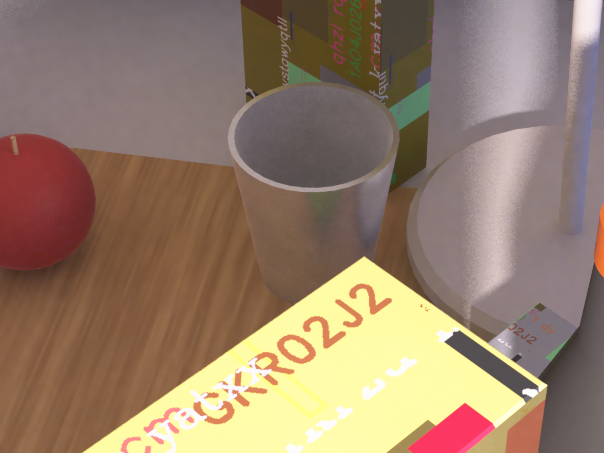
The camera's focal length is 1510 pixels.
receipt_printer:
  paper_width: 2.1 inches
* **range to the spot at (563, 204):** 29.1 inches.
